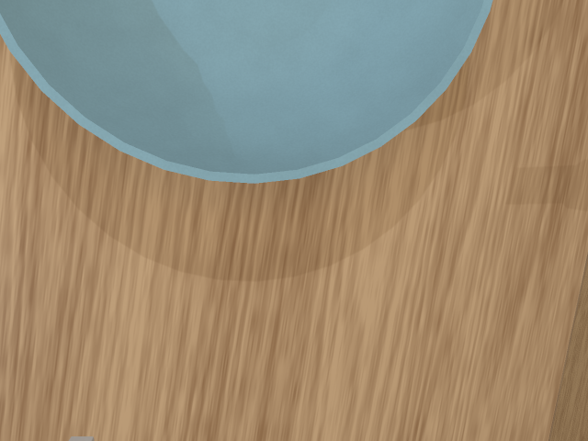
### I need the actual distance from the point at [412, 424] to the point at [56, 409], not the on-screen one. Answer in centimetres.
about 14.8 centimeters

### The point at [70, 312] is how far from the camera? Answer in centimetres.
about 24.4 centimeters

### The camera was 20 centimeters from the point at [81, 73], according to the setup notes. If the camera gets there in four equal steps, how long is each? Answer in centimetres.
5 centimeters

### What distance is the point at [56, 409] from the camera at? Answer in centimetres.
about 24.3 centimeters

